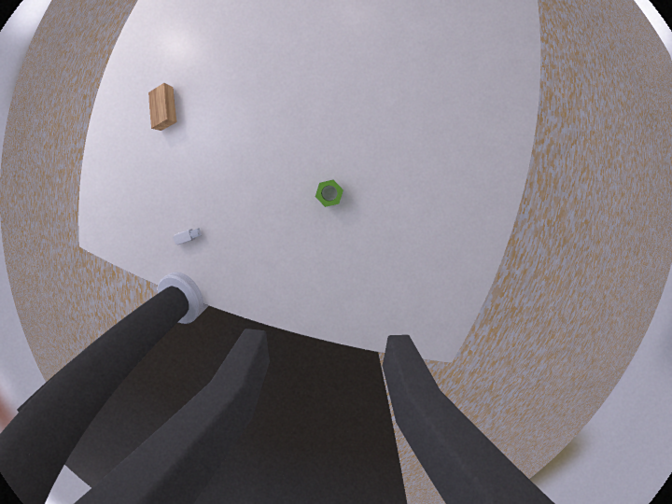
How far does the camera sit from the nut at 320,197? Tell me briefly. 31.2 cm from the camera.
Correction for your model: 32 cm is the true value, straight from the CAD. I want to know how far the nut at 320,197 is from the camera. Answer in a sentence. The stated value is 32 cm.
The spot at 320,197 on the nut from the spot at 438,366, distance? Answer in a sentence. I get 137.7 cm.
